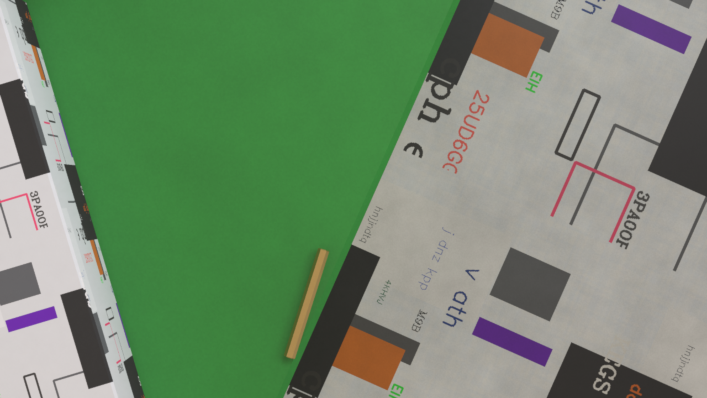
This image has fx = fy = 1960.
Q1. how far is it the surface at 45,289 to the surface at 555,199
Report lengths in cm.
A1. 80.8 centimetres.

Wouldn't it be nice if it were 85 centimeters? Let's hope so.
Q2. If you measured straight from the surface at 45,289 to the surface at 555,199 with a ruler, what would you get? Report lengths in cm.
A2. 80.8 centimetres.

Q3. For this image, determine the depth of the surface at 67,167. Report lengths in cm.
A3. 59.1 centimetres.

